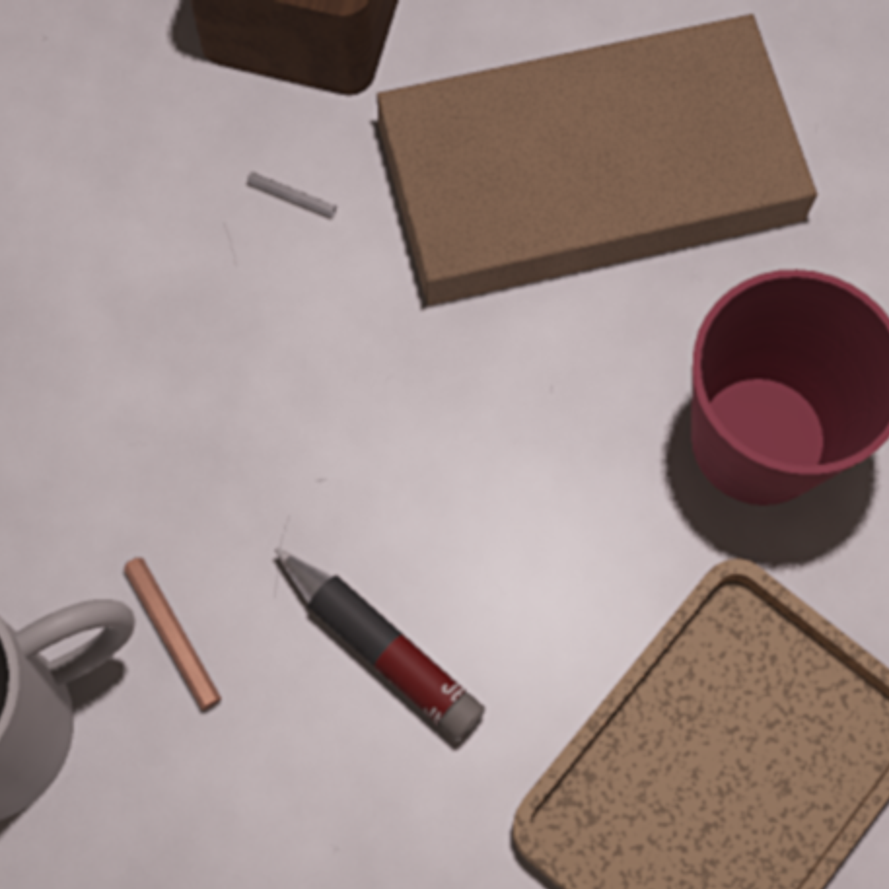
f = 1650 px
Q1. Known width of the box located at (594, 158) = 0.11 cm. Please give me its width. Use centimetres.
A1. That 0.11 cm doesn't fit this picture. I'd estimate 9.1 cm.

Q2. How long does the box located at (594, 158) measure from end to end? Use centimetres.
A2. 16.5 cm

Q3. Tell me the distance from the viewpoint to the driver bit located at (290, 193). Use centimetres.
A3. 68.8 cm

